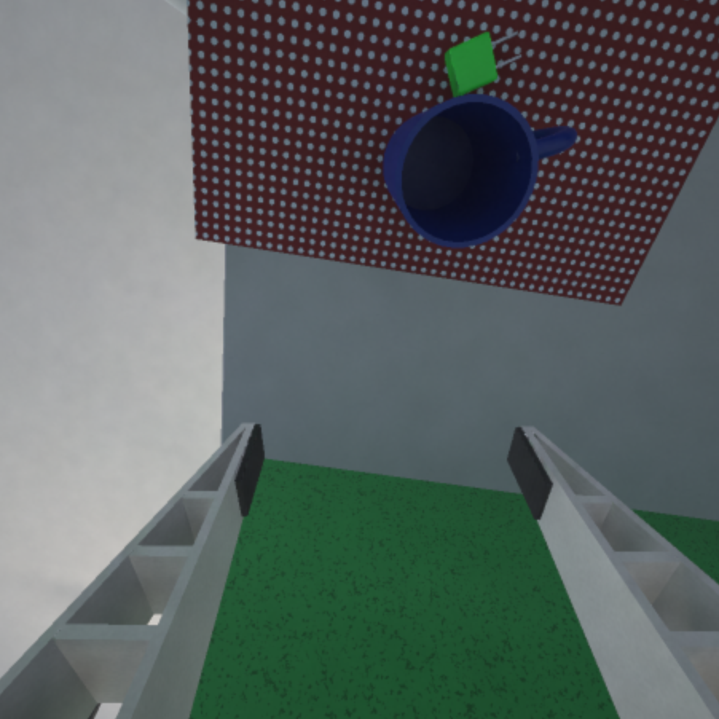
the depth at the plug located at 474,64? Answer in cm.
22.9
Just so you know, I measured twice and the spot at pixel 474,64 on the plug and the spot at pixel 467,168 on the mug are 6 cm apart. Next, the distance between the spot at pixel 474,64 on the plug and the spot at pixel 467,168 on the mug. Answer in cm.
6
